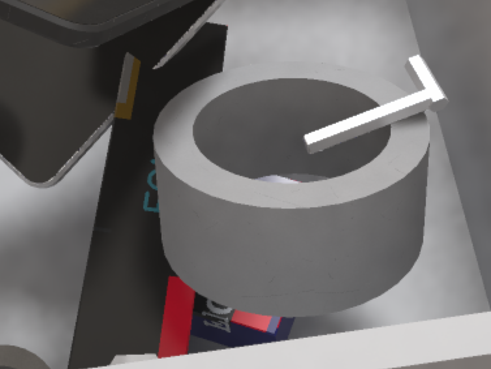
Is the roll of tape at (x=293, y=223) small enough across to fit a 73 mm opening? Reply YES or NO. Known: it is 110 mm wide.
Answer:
NO.
